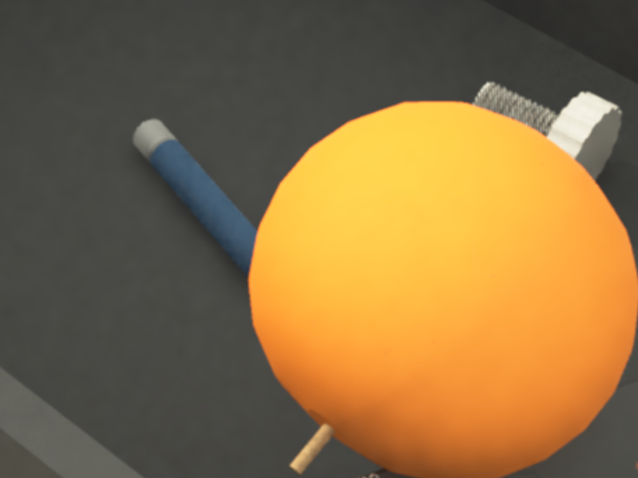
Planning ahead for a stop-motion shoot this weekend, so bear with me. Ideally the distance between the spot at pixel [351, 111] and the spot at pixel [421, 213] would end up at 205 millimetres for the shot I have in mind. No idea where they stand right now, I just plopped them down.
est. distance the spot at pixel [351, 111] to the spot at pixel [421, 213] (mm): 213
